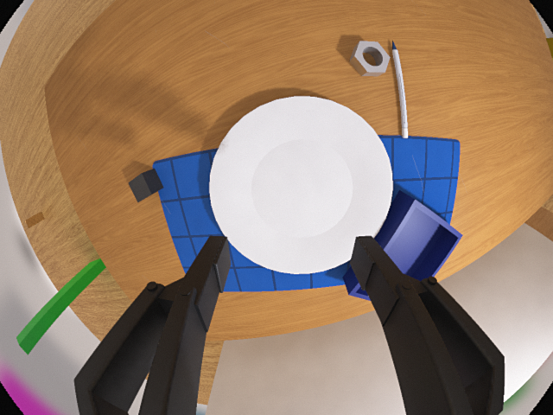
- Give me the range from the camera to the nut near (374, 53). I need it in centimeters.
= 16.5
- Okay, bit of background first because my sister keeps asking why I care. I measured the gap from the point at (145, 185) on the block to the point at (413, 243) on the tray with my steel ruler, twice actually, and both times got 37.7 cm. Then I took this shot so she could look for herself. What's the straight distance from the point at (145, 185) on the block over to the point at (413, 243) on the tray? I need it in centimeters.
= 37.7
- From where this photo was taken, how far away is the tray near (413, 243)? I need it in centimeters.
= 25.4
